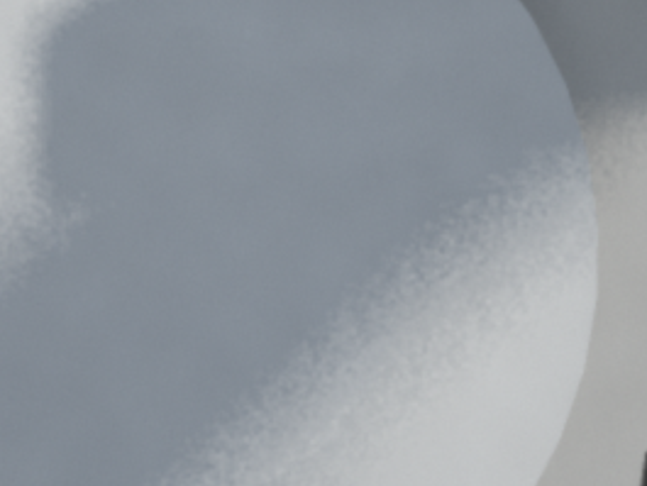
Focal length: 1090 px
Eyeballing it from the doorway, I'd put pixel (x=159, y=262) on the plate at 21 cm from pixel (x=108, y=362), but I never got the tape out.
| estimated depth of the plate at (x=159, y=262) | 23.1 cm. |
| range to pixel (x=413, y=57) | 24 cm. |
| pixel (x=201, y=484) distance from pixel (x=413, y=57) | 10.3 cm. |
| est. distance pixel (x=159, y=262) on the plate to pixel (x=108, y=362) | 2.4 cm. |
